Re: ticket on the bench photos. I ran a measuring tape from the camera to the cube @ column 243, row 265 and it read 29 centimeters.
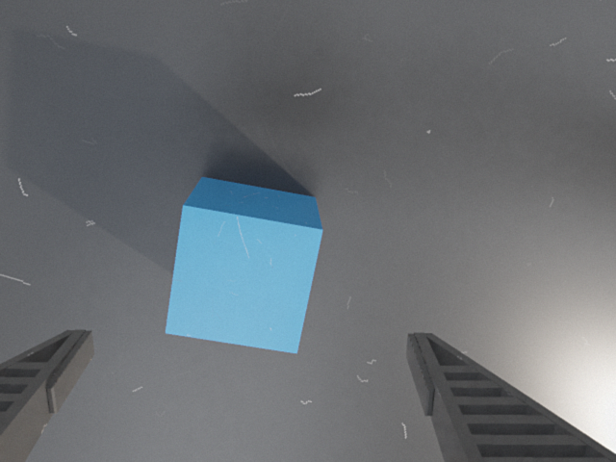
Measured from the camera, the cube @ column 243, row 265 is 29 centimeters away.
